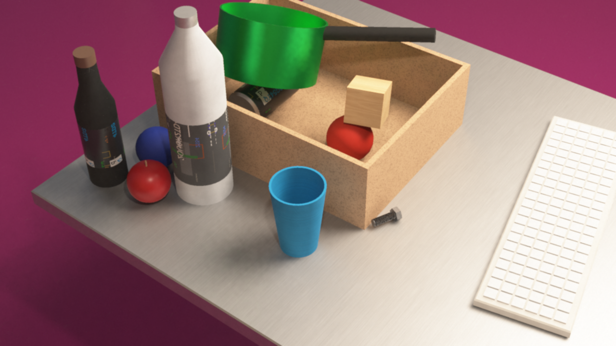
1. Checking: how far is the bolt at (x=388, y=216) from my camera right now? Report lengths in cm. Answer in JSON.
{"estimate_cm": 131.5}
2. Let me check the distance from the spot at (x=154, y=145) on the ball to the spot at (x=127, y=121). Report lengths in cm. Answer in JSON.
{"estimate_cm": 114.5}
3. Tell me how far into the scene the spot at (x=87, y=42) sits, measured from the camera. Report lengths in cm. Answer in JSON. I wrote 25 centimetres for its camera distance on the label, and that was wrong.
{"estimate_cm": 277.1}
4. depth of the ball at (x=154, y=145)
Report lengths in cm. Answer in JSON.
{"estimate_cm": 137}
